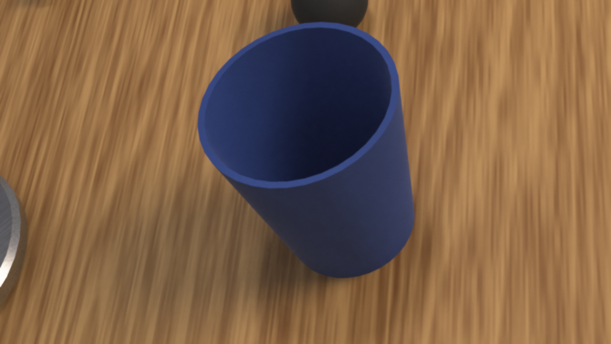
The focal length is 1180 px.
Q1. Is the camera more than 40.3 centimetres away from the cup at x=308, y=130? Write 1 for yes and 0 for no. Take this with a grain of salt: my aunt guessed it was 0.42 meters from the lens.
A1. 1.

